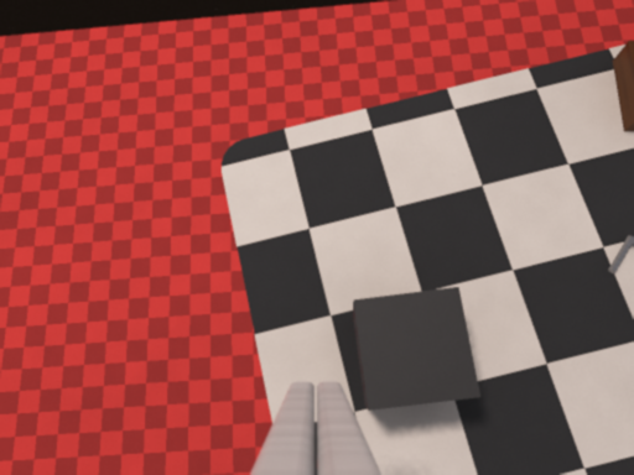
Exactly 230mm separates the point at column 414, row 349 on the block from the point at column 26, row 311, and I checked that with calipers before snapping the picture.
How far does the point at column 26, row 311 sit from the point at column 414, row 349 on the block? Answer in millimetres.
230mm

